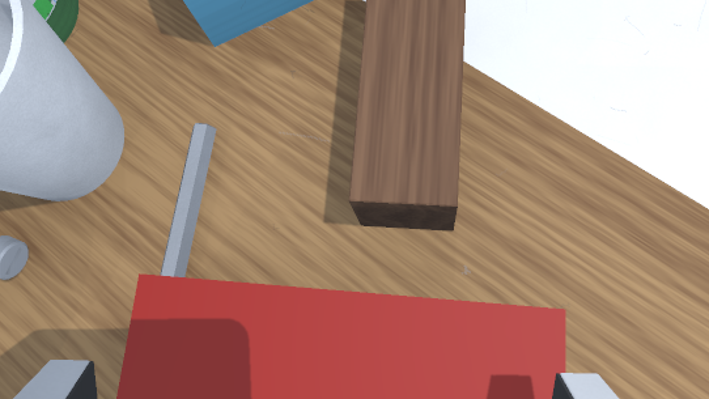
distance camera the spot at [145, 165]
About 23.8 centimetres
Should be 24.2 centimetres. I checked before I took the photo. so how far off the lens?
24.2 centimetres
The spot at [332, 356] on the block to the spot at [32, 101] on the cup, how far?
About 11.4 centimetres
